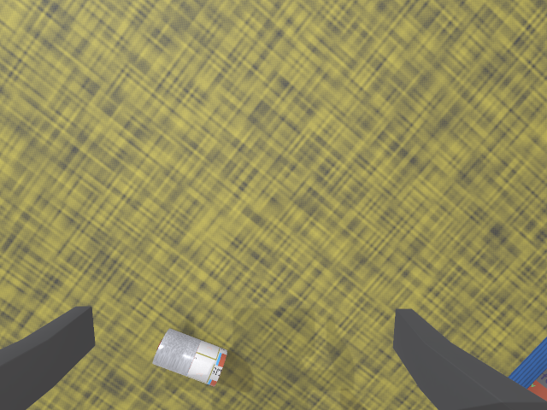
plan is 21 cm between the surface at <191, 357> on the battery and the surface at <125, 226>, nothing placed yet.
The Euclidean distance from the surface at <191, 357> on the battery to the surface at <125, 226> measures 11 cm.
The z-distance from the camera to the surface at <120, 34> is 20 cm.
